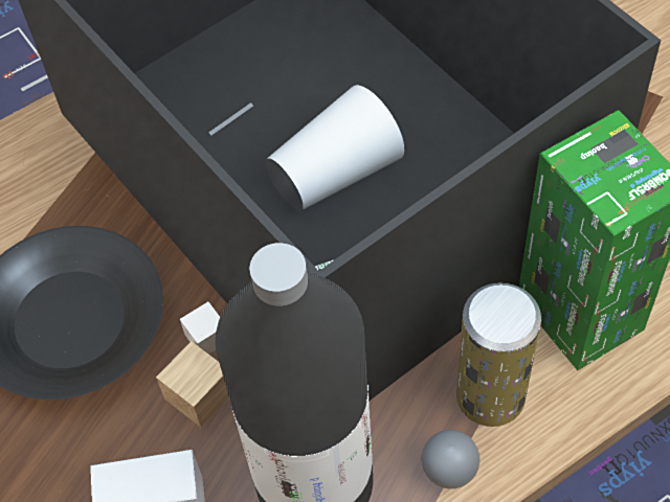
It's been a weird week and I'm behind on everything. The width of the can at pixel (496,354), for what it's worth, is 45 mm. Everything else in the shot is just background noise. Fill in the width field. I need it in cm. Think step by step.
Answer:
Actual span: about 4.5 cm (given)
Answer: 4.5 cm
